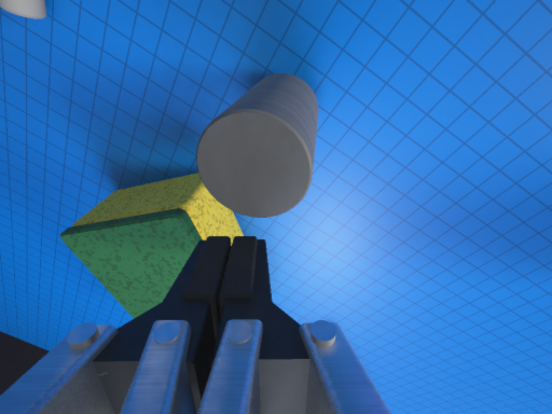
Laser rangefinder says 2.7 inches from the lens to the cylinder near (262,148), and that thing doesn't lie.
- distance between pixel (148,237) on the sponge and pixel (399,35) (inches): 5.1
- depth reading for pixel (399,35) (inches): 3.9
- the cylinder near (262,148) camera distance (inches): 2.7
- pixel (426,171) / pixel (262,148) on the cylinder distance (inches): 3.7
